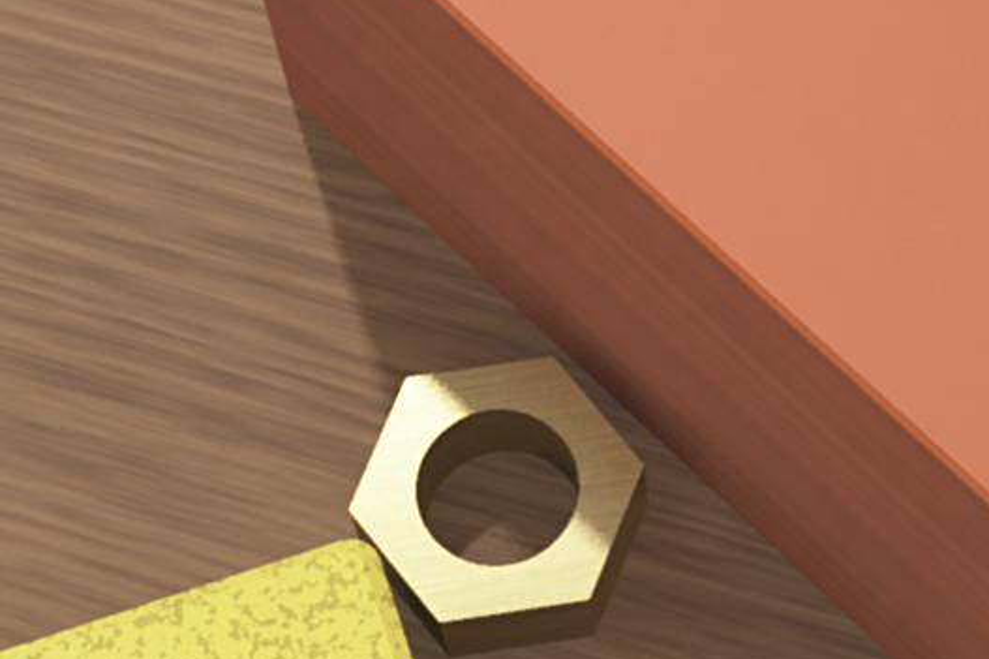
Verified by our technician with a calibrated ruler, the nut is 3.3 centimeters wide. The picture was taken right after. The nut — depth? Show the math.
Real size = 3.3 cm (given)
Opposite edges: (354, 529), (644, 485)
Apparent size = sqrt((644 - 354)^2 + (529 - 485)^2) = 293 px
Focal length ≈ 4250 px
Distance = focal length * real size / apparent size = 4250 * 3.3 / 293 = 47.9 cm
